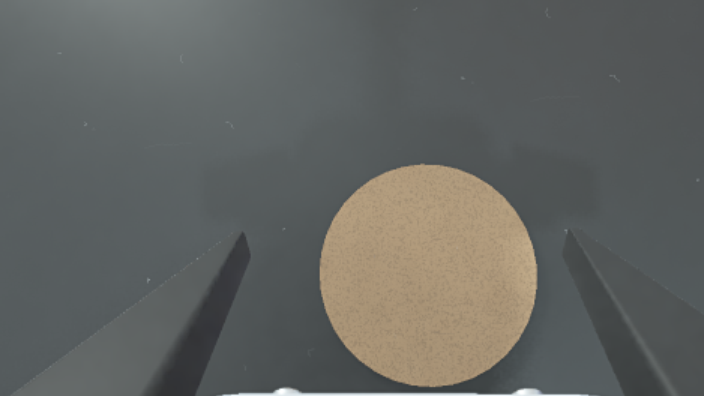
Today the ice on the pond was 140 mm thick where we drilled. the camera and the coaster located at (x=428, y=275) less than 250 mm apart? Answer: yes
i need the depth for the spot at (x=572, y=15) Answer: 181 mm
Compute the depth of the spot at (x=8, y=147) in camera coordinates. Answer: 206 mm
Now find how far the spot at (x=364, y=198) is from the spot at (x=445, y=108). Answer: 54 mm
